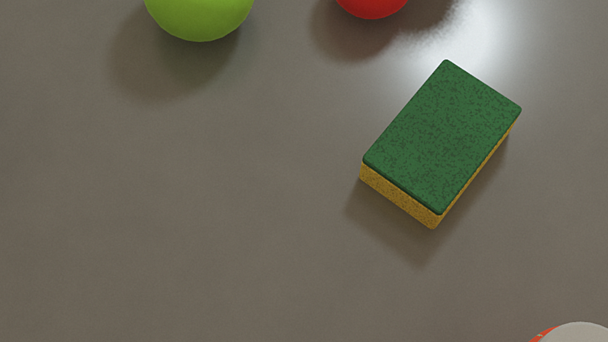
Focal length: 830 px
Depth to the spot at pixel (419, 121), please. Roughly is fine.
56 cm.

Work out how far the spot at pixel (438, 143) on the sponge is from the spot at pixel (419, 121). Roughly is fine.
2 cm.

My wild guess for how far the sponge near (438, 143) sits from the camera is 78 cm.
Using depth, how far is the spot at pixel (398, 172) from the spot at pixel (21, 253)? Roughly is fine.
26 cm.

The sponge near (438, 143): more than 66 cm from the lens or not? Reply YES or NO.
NO.

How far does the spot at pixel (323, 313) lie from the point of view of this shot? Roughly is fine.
54 cm.

